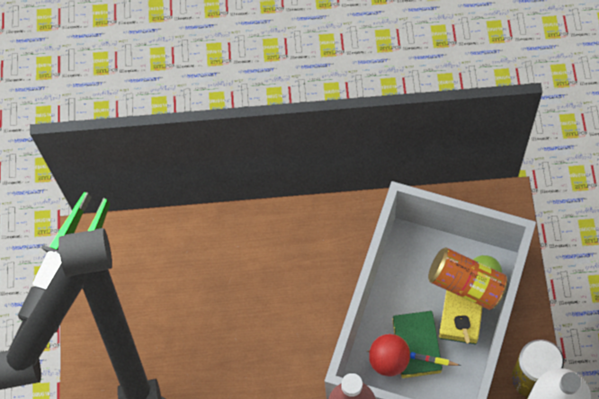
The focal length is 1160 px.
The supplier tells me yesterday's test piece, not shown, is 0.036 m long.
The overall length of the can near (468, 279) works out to 0.13 m.
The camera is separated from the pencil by 1.99 m.
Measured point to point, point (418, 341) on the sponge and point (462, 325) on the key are 0.09 m apart.
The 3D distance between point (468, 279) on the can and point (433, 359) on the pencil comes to 0.16 m.
